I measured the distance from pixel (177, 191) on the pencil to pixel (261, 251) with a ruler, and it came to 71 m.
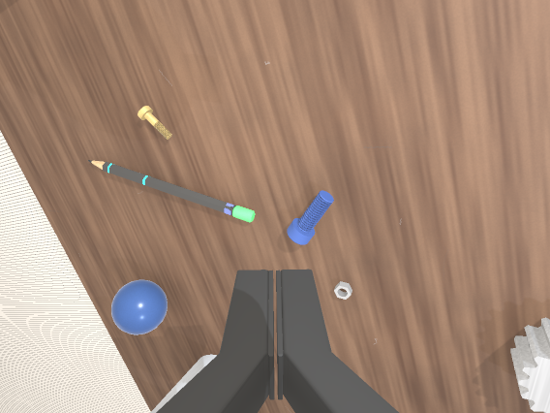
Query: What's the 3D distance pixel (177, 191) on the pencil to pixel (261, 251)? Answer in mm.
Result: It looks closer to 71 millimeters, so I'd double-check that 71 m.
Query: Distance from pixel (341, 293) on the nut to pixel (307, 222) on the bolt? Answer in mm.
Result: 59 millimeters.
